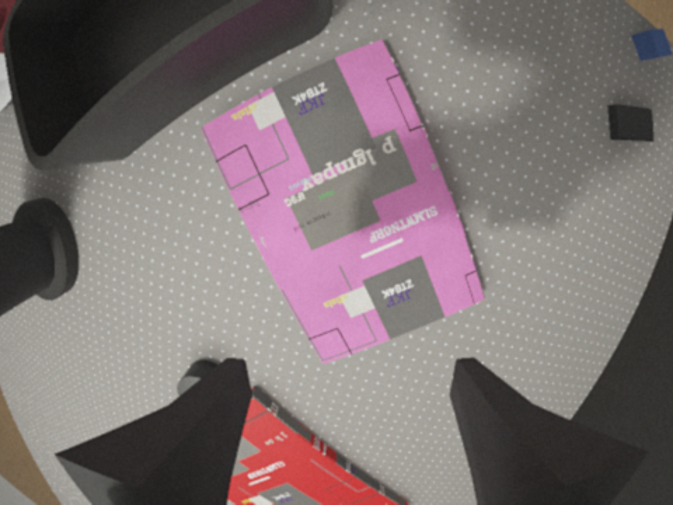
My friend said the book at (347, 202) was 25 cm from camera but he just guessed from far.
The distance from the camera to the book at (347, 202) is 19 cm.
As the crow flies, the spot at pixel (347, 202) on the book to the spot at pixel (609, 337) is 26 cm.
